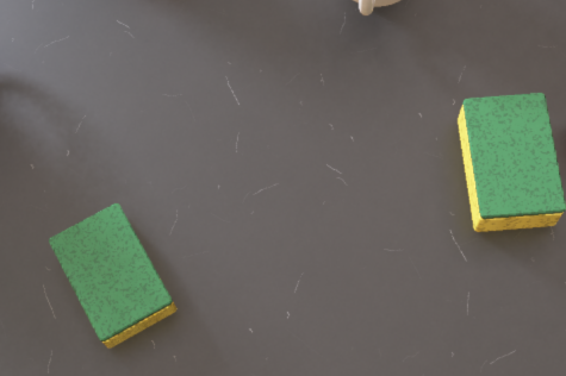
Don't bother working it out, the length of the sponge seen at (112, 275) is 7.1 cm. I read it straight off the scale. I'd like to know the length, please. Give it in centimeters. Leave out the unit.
7.1

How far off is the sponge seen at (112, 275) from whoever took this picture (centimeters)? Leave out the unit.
54.5

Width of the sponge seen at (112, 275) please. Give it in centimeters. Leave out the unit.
4.4

